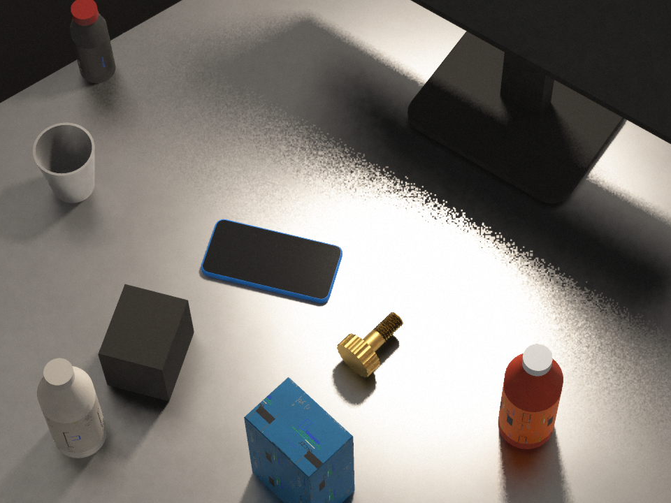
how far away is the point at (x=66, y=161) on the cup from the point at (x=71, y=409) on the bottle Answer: It's about 0.37 m.
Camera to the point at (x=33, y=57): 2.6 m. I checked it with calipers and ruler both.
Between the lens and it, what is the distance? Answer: It's 2.6 m.
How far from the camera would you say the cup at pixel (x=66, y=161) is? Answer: It's 2.26 m away.
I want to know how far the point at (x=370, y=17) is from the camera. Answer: 2.37 m.
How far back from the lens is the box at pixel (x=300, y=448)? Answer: Depth: 1.94 m.
